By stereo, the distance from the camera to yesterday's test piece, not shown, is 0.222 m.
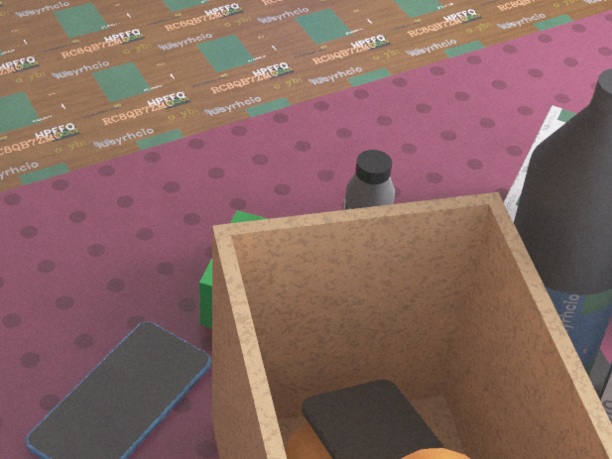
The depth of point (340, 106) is 1.226 m.
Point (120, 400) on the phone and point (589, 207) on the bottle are 0.396 m apart.
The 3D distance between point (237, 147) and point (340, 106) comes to 0.125 m.
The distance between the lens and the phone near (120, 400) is 0.938 m.
